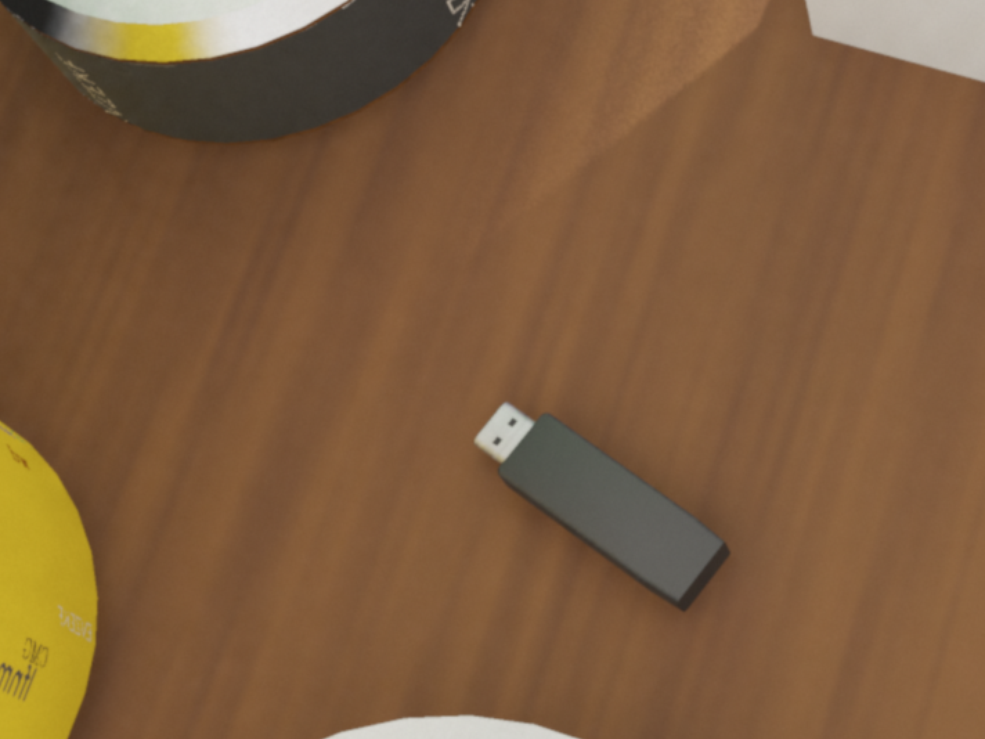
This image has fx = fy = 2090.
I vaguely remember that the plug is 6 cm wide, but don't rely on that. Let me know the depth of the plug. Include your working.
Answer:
Physical size ≈ 1.2 cm
Edge pixels: (573, 535), (623, 467)
Apparent size = sqrt((623 - 573)^2 + (535 - 467)^2) = 84 px
Depth = focal length * physical size / apparent size = 2090 * 1.2 / 84 = 29.9 cm
